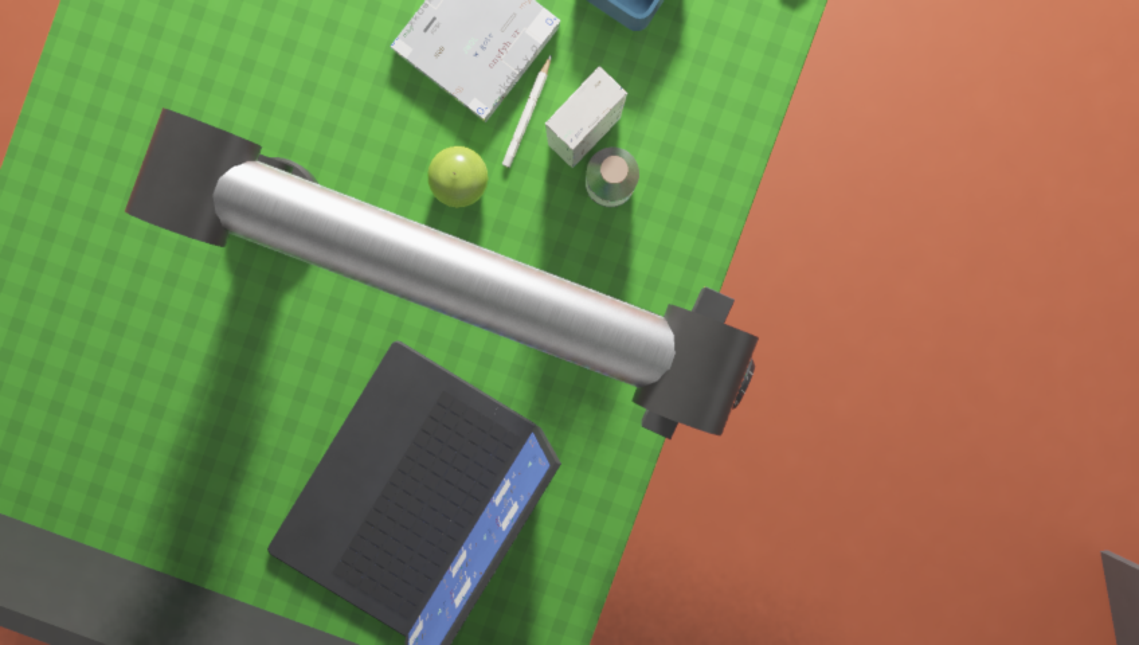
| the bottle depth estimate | 1.21 m |
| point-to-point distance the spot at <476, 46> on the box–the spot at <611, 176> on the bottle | 0.26 m |
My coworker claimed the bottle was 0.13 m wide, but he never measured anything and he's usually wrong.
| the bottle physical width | 0.06 m |
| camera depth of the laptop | 1.34 m |
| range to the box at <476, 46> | 1.32 m |
